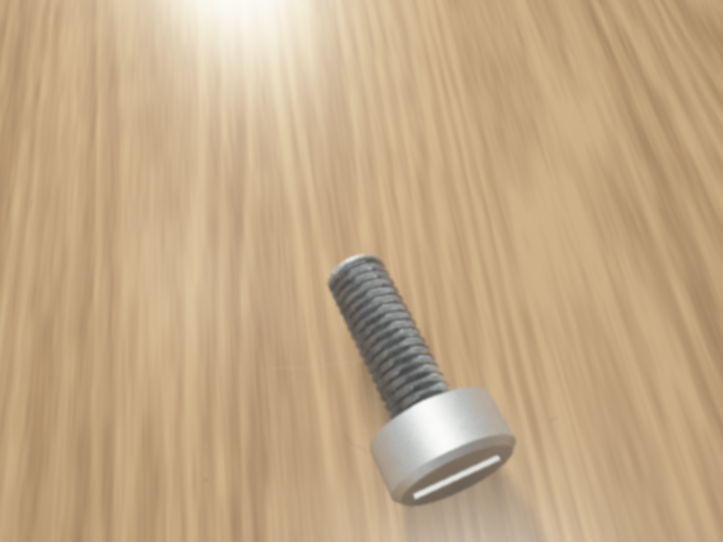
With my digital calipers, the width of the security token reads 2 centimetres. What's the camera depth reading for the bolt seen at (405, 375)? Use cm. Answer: That's 18.3 centimetres.
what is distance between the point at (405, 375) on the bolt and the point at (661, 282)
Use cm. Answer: Roughly 7.5 centimetres.
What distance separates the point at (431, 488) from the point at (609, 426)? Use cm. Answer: My estimate is 4.7 centimetres.
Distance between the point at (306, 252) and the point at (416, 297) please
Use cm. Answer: They're about 3.5 centimetres apart.
